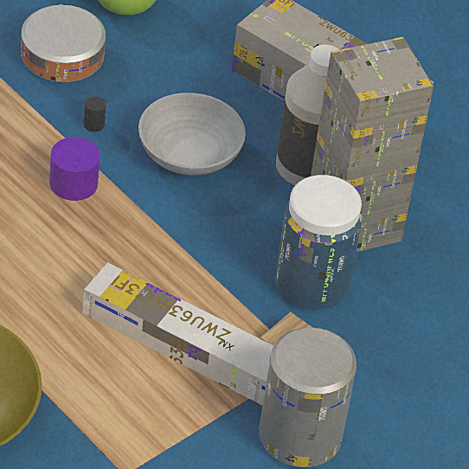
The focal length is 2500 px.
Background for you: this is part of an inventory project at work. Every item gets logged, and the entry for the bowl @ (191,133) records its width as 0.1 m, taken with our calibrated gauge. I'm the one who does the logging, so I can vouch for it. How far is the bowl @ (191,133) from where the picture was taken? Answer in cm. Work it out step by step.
Real size ≈ 10.0 cm (your figure)
Edge pixels: (139, 134), (245, 134)
Size in pixels = 245 − 139 = 106 px
Depth = focal length × real size / size in pixels = 2500 × 10.0 / 106 = 235.8 cm
